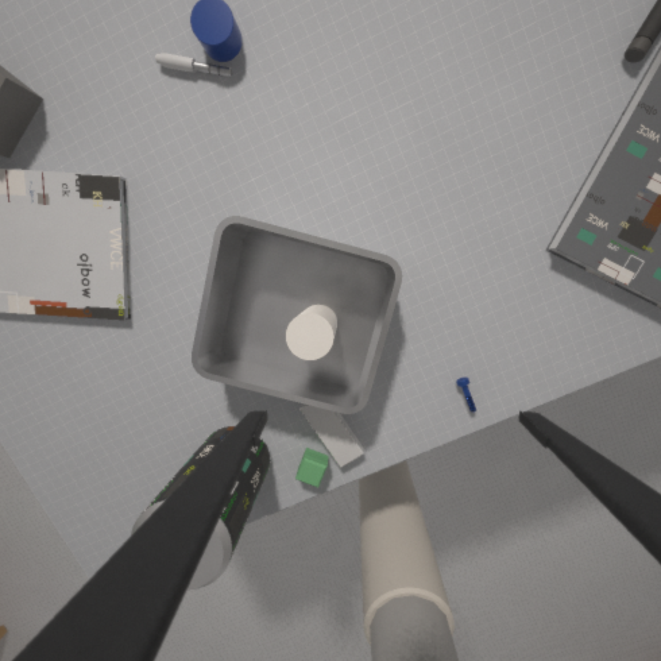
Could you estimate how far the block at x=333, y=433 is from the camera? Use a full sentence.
Seen from the camera, the block at x=333, y=433 lies at a depth of 32.8 centimetres.

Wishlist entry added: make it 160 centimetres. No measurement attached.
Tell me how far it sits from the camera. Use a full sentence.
The depth of the block at x=333, y=433 is 32.8 centimetres.

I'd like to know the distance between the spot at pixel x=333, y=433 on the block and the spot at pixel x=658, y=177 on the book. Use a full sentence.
Measured point to point, the spot at pixel x=333, y=433 on the block and the spot at pixel x=658, y=177 on the book are 33.7 centimetres apart.

